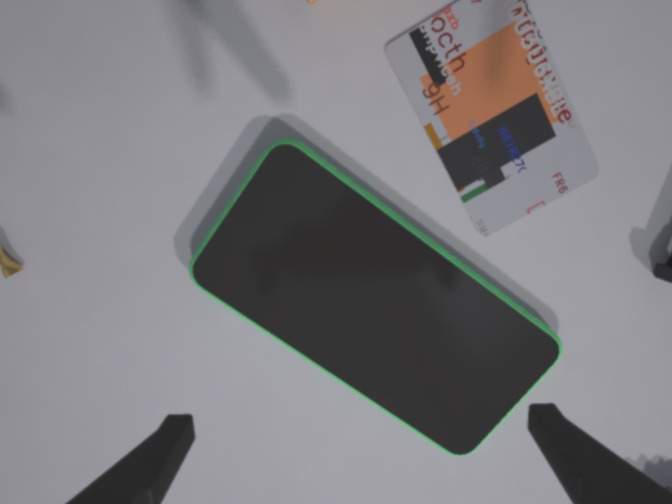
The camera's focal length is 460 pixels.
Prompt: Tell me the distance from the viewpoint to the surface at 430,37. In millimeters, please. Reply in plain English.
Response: In camera coordinates, the surface at 430,37 has a depth of 174 mm.

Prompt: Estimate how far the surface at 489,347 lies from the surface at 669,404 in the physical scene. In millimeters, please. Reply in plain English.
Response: Taking depth into account, the surface at 669,404 and the surface at 489,347 are 95 mm apart.

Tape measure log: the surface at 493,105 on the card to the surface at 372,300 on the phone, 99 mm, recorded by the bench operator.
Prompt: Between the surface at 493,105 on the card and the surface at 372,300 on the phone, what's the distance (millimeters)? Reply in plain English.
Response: Measured in 3D, the distance from the surface at 493,105 on the card to the surface at 372,300 on the phone is 99 mm.

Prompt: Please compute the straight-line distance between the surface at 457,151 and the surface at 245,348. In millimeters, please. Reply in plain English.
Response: The 3D distance between the surface at 457,151 and the surface at 245,348 comes to 135 mm.

